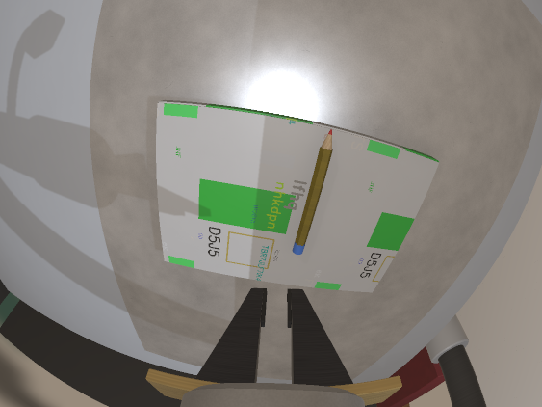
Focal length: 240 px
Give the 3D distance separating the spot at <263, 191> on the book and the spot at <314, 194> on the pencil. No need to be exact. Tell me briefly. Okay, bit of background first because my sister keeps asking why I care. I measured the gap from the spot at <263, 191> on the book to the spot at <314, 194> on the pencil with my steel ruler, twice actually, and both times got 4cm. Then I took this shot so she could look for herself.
It comes to 4cm.
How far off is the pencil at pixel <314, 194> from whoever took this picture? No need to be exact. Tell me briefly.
It's 17cm away.
